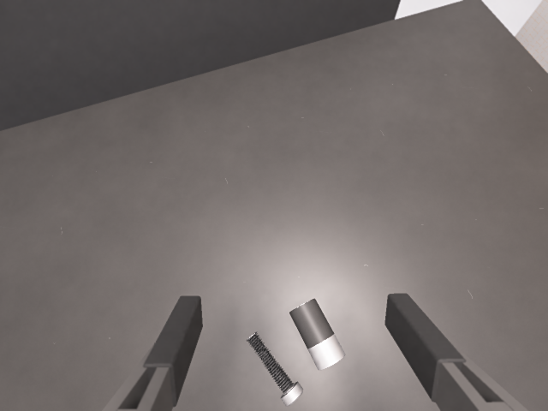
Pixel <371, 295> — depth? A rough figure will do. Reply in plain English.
The camera is separated from pixel <371, 295> by 27 cm.

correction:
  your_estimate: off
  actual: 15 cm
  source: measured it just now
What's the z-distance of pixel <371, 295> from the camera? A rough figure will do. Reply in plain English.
Seen from the camera, pixel <371, 295> lies at a depth of 15 cm.

